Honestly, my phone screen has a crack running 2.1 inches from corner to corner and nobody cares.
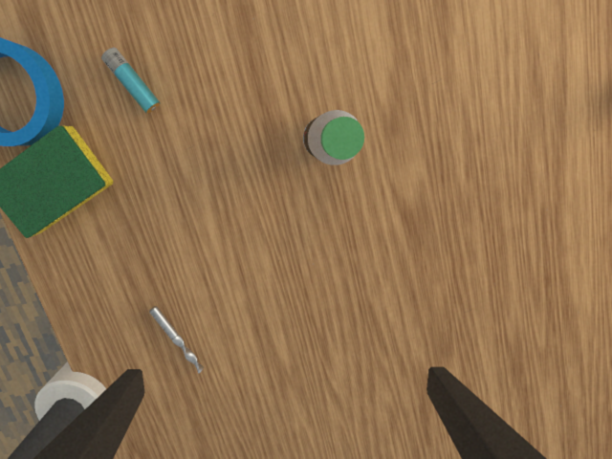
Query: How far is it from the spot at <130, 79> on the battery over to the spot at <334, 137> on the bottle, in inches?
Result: 8.8 inches
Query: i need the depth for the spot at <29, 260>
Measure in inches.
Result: 15.6 inches
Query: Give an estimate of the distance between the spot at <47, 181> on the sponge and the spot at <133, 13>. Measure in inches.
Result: 7.5 inches
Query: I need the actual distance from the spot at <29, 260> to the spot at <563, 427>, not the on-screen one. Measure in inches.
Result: 27.7 inches
